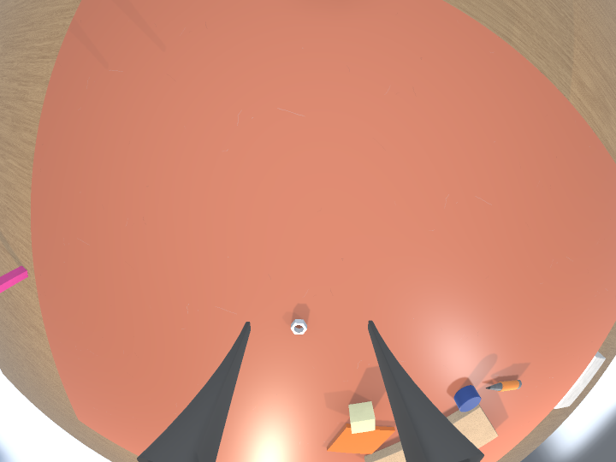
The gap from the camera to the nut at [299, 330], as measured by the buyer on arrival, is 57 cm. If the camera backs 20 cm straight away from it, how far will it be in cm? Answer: 77 cm
